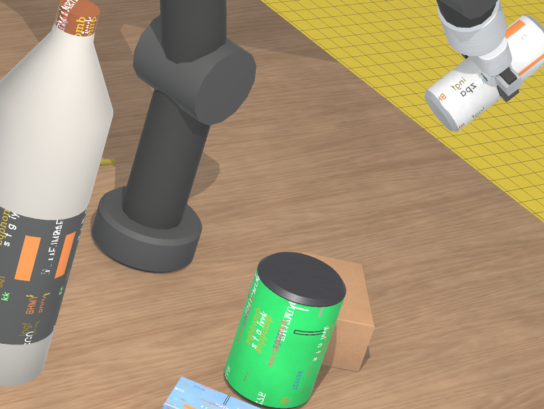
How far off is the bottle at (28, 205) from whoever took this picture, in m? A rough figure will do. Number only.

1.7

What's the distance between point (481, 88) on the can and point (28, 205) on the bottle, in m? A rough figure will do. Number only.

0.7

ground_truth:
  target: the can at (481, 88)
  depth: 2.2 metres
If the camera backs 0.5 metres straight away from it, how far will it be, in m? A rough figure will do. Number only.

2.7

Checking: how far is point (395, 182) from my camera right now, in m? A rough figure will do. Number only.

2.2

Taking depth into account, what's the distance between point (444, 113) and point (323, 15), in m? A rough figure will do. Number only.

1.8

